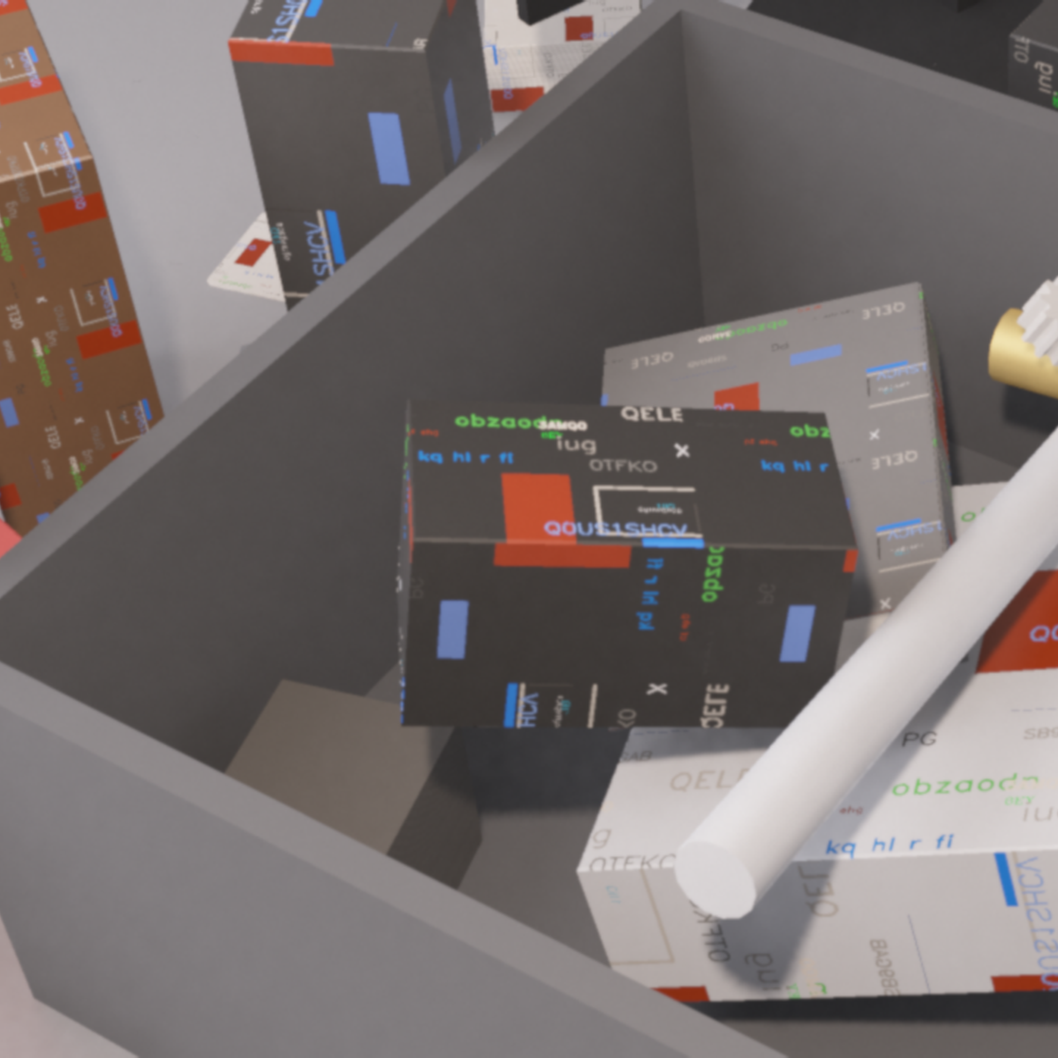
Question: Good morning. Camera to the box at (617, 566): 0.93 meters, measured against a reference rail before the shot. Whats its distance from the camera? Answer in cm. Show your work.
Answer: Distance from the camera: about 93.0 cm (your figure)
Answer: 93.0 cm
